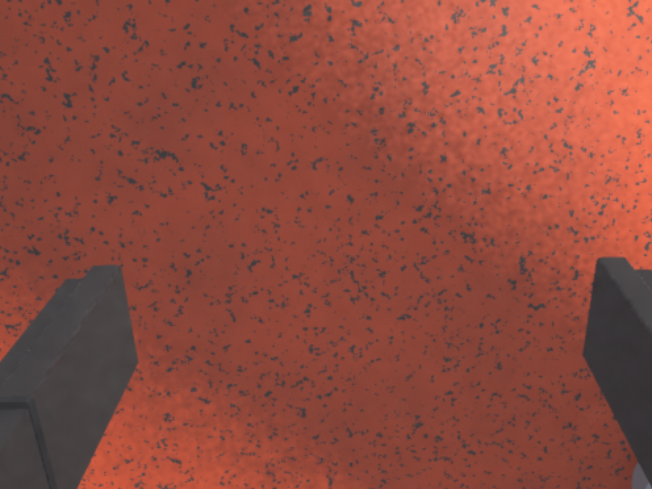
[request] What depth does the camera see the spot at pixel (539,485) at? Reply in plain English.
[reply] Relative to the camera, the spot at pixel (539,485) sits at a depth of 45.5 centimeters.
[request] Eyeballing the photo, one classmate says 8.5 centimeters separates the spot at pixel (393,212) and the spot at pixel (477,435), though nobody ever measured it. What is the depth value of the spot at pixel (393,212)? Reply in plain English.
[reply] The spot at pixel (393,212) is at a depth of 36.5 centimeters.
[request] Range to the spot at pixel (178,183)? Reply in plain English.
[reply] Relative to the camera, the spot at pixel (178,183) sits at a depth of 35.6 centimeters.
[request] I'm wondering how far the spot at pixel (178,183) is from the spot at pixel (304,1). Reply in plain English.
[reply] The segment joining the spot at pixel (304,1) and the spot at pixel (178,183) has a length of 11.7 centimeters.
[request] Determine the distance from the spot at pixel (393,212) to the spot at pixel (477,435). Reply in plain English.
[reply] The vector from the spot at pixel (393,212) to the spot at pixel (477,435) has a length of 17.1 centimeters.
